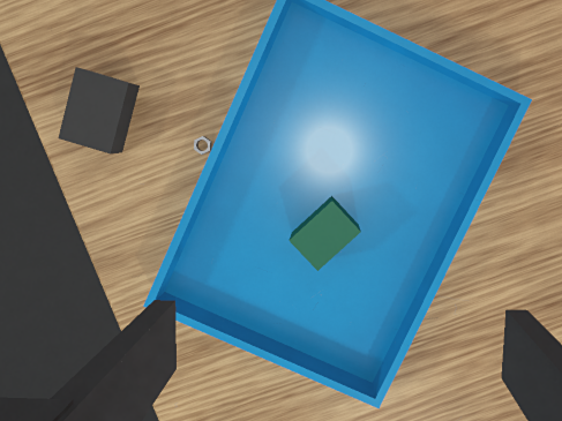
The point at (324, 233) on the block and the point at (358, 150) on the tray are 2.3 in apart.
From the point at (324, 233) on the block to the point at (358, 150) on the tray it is 2.3 in.
